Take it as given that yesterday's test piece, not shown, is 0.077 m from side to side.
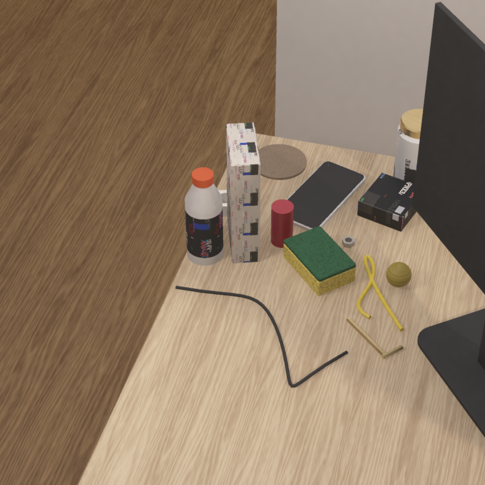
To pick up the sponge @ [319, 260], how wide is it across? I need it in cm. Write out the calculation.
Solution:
Depth ≈ 175.7 cm
Edges: (301, 276), (337, 244)
Apparent size = √((337 - 301)² + (276 - 244)²) = 48 px
Focal length ≈ 1240 px
Actual size = depth × apparent size / focal length = 175.7 × 48 / 1240 = 6.8 cm
